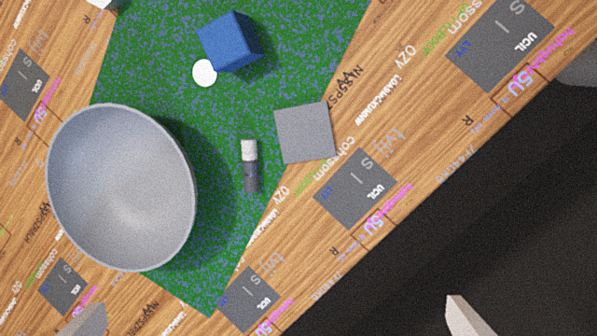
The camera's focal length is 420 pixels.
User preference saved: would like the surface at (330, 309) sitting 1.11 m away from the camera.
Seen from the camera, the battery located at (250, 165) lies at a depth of 0.393 m.
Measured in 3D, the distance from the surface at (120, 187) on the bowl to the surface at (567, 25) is 0.432 m.
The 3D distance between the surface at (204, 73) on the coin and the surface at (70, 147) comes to 0.158 m.
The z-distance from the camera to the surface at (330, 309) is 1.236 m.
